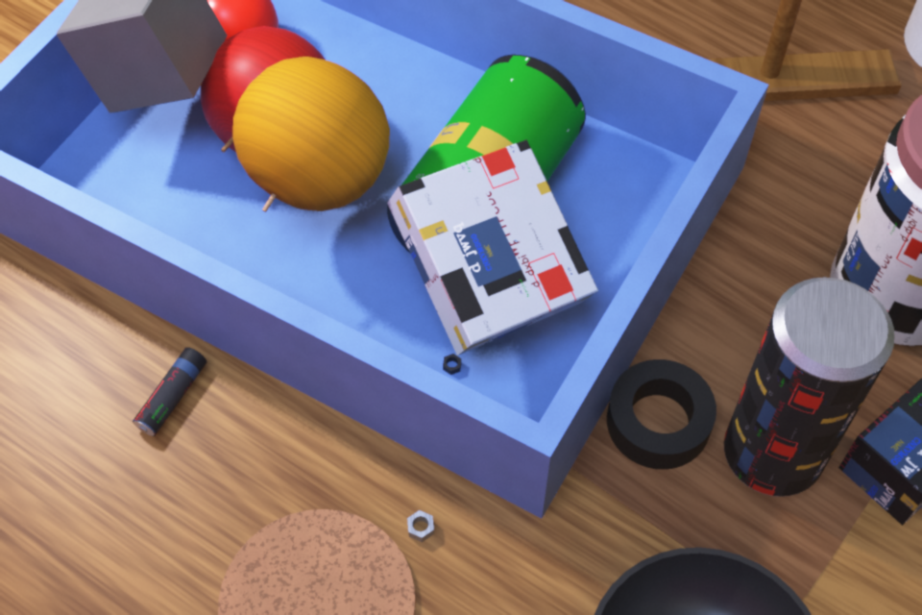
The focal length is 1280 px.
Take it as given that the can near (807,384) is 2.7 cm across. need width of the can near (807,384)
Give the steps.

Actual size ≈ 2.7 cm (as stated)
So the width is 2.7 cm.
